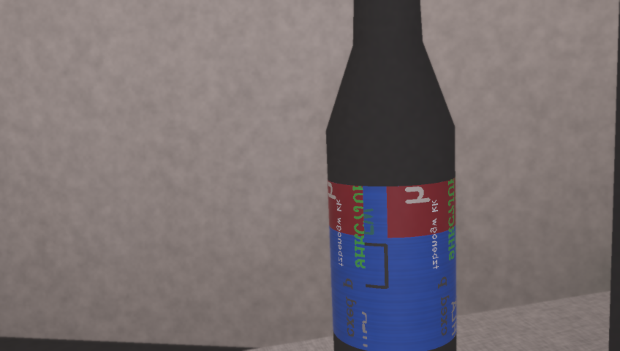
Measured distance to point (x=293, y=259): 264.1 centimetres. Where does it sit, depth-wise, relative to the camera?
264.1 centimetres
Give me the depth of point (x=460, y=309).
253 centimetres
